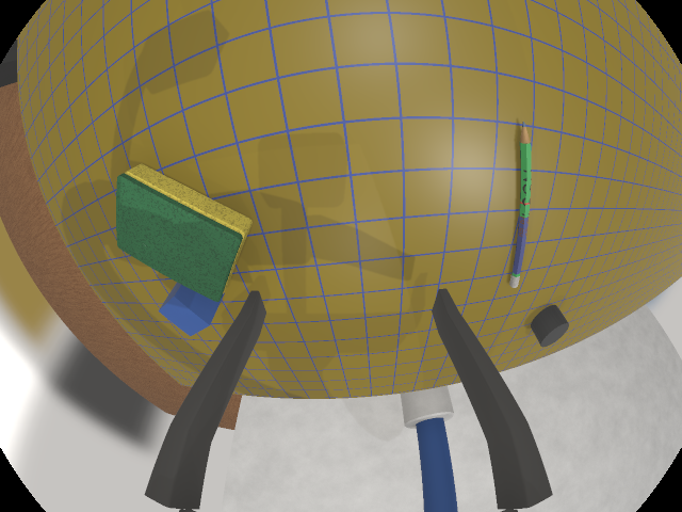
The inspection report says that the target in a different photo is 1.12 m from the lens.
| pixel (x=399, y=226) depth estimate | 0.14 m |
